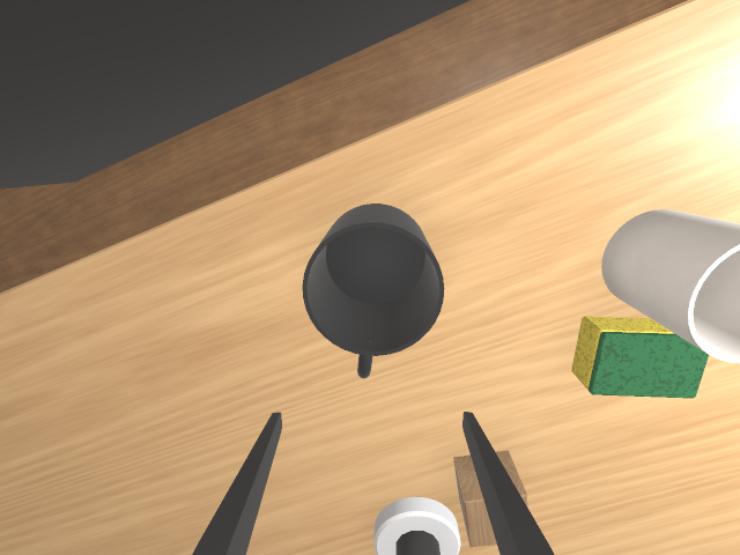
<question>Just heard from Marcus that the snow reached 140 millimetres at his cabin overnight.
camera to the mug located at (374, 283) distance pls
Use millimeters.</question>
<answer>336 millimetres</answer>
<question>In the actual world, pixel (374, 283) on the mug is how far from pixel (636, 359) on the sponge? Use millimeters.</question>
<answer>219 millimetres</answer>
